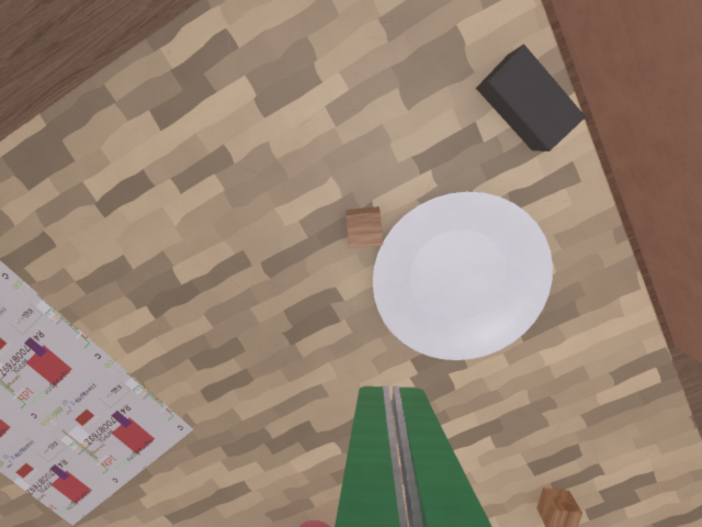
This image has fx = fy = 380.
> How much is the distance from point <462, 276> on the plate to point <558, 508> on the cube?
Approximately 10.2 in.
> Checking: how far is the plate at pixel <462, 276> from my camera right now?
Approximately 13.2 in.
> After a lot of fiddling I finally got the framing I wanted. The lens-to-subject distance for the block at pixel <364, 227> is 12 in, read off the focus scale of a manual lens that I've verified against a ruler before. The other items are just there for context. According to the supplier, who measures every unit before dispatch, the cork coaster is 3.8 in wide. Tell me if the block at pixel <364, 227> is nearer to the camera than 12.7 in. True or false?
True.
